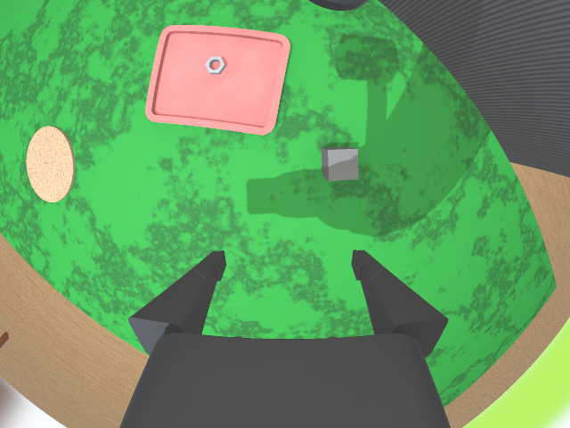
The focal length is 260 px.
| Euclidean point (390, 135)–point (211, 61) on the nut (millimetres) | 193 |
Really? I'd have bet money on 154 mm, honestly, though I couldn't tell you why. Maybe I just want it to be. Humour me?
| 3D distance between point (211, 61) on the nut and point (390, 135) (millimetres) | 193 |
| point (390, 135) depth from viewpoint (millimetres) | 250 |
